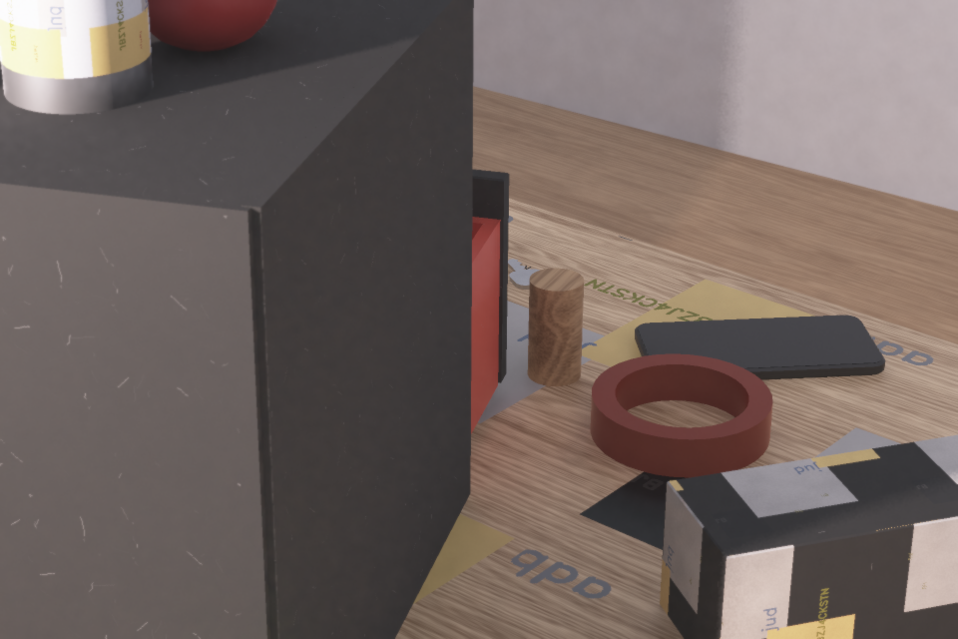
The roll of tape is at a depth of 111.3 centimetres.
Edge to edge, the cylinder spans 3.1 centimetres.
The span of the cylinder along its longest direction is 7 centimetres.
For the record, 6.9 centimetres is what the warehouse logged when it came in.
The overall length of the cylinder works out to 6.9 centimetres.
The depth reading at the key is 133.8 centimetres.
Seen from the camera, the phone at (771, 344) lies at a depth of 123.8 centimetres.
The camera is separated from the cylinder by 118.8 centimetres.
